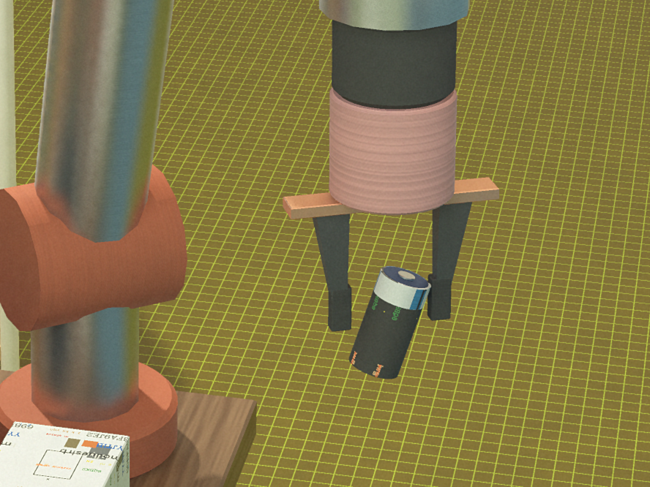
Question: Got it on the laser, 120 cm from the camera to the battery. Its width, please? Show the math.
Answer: Distance = 120.0 cm (your figure)
Edge pixels: (364, 313), (414, 331)
Span in the image = sqrt((414 - 364)^2 + (331 - 313)^2) = 53 px
Focal length: about 2440 px
Actual span = distance * span in the image / focal length = 120.0 * 53 / 2440 = 2.6 cm
